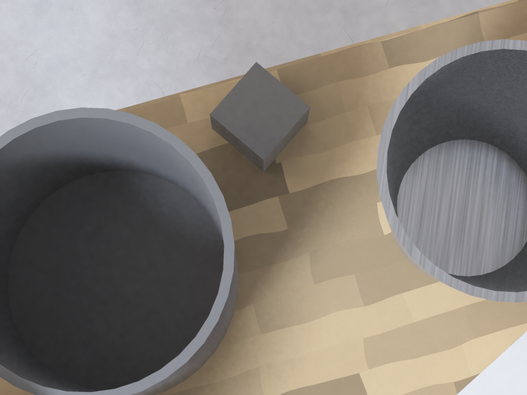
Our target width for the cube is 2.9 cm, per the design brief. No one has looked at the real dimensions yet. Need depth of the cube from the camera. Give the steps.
Physical size: about 2.9 cm
Endpoints: (230, 91), (289, 142)
Size in the image = sqrt((289 - 230)^2 + (142 - 91)^2) = 78 px
Focal length: about 1330 px
Distance from the camera = focal length * physical size / size in the image = 1330 * 2.9 / 78 = 49.4 cm
